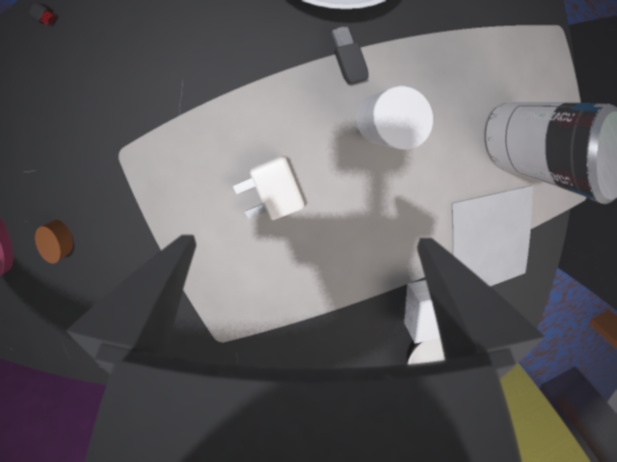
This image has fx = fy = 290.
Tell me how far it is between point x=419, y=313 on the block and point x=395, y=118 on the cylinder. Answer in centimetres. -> approx. 16.5 centimeters
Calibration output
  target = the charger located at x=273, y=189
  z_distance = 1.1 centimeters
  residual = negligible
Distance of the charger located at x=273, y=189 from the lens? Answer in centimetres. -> That 1.1 centimeters doesn't fit this picture. I'd estimate 21 centimeters.
